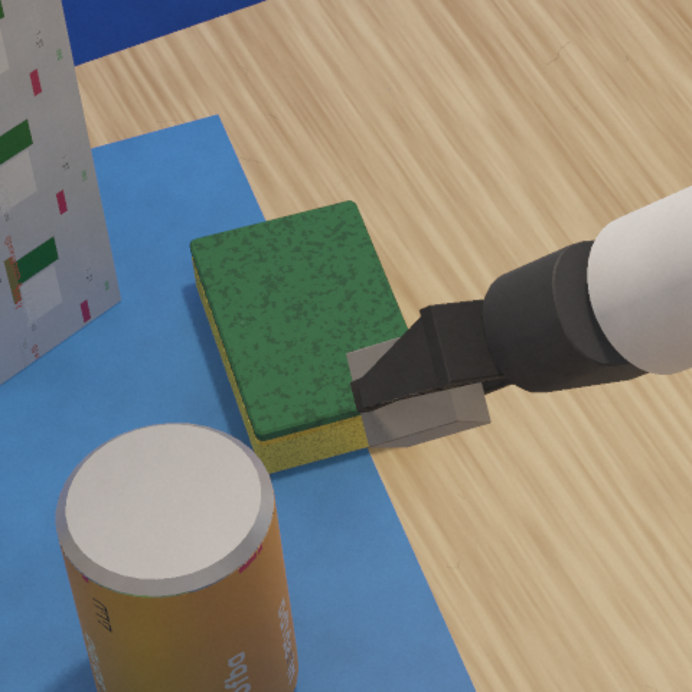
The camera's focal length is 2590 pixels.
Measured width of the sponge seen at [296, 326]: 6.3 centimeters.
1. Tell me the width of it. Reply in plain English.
The width of the sponge seen at [296, 326] is 6.3 centimeters.
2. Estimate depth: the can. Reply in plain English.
The camera sees the can at a depth of 74.2 centimeters.
